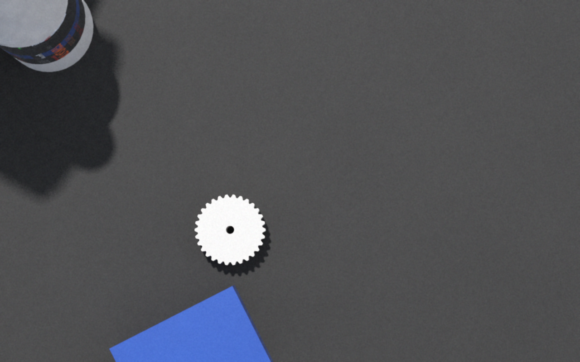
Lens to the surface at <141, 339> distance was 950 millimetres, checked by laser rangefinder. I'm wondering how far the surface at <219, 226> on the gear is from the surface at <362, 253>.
about 99 millimetres
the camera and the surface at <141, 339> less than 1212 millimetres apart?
yep
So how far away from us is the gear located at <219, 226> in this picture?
about 973 millimetres
